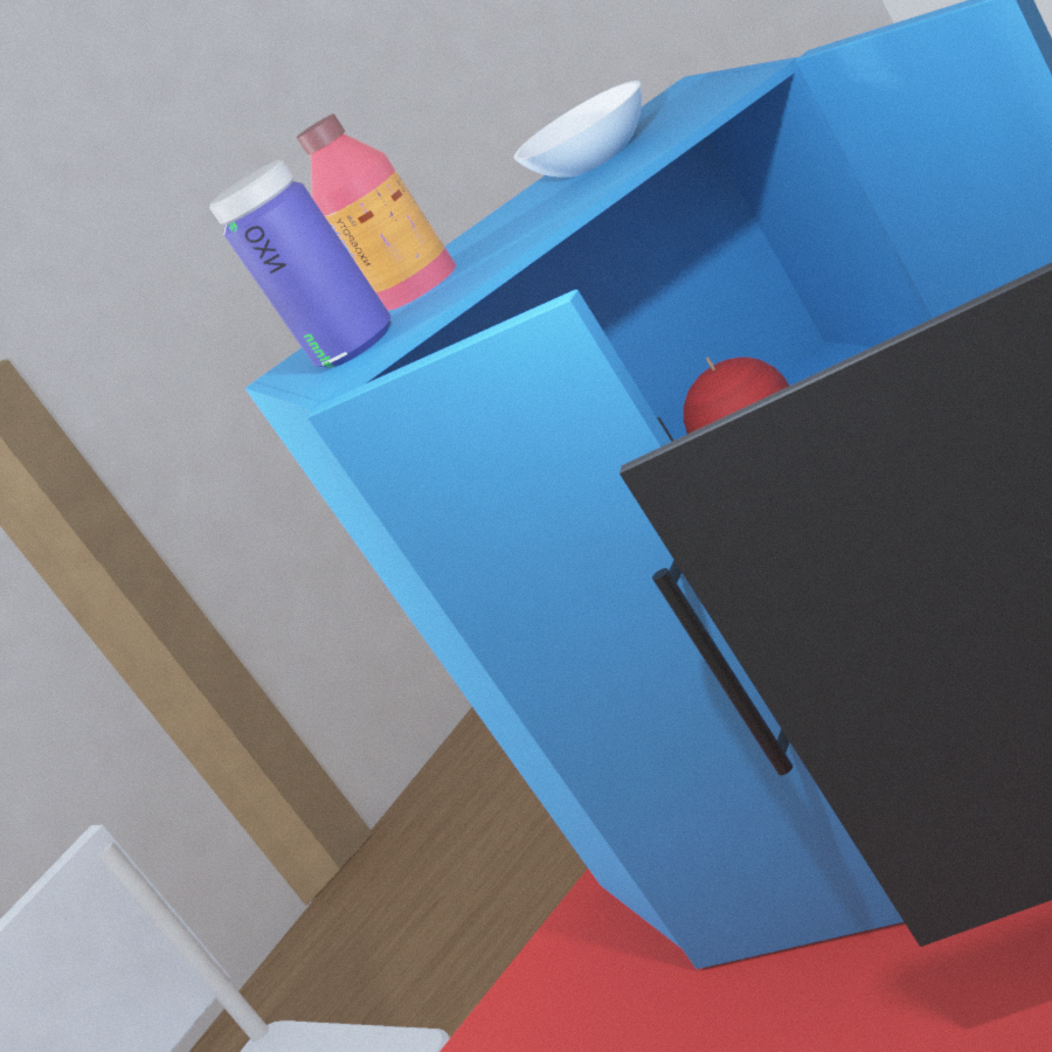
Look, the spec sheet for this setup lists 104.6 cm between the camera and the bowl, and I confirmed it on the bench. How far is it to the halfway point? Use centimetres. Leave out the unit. 52.3
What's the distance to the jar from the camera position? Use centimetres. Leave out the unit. 95.9
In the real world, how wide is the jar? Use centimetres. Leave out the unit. 4.9
